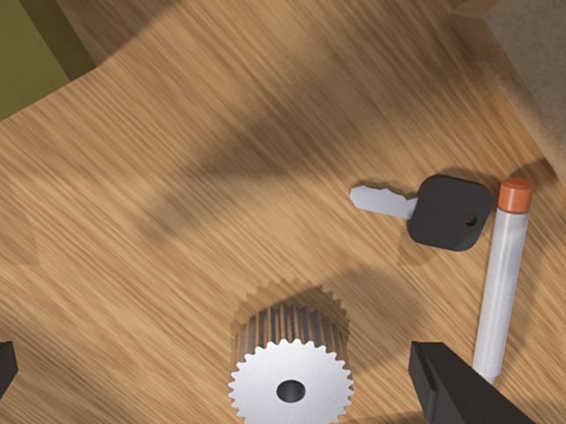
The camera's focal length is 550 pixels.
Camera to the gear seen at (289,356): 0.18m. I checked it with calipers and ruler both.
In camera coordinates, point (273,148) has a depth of 0.174m.
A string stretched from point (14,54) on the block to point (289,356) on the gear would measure 0.119m.
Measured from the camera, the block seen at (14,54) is 0.137m away.
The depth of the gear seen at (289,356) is 0.18m.
